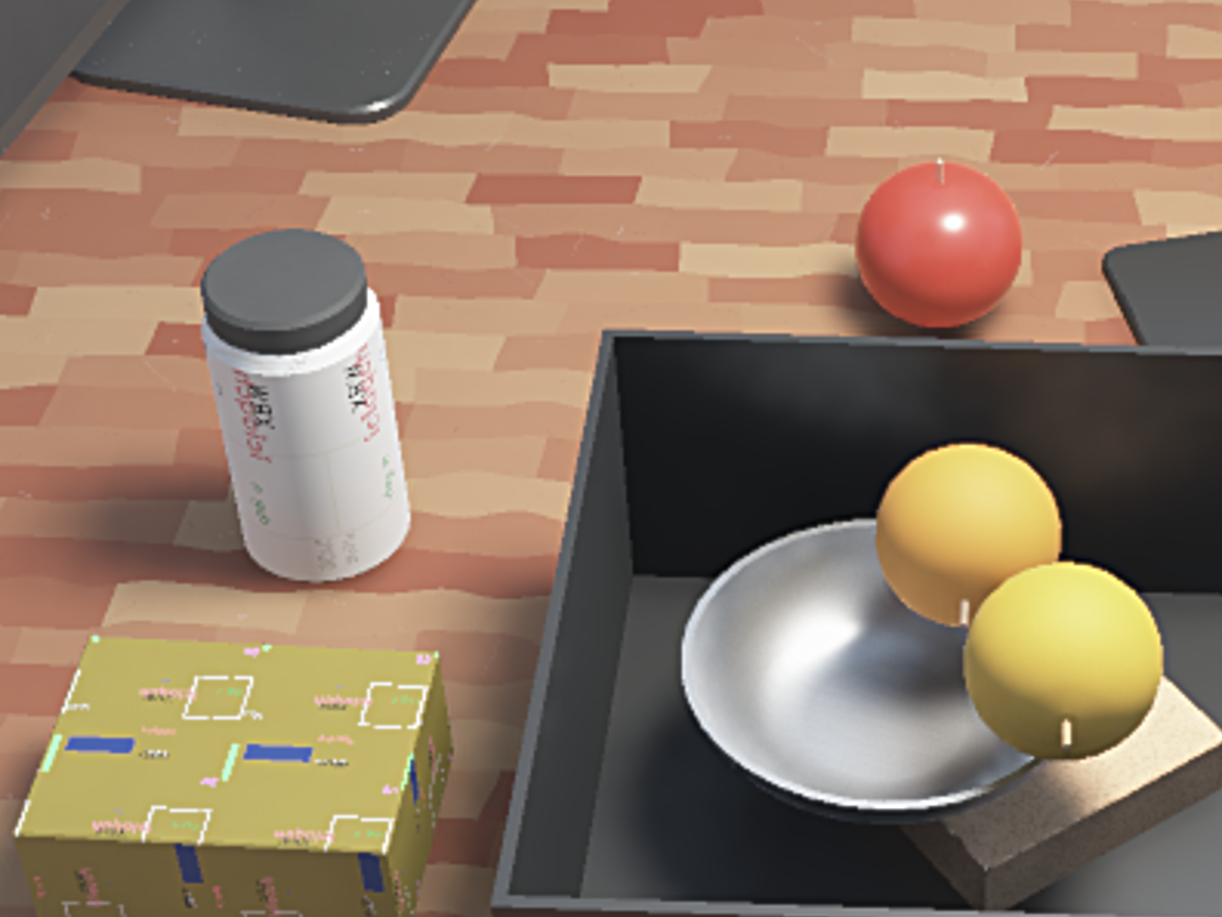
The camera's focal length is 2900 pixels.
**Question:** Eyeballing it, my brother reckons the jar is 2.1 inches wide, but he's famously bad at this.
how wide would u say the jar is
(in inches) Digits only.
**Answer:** 2.4

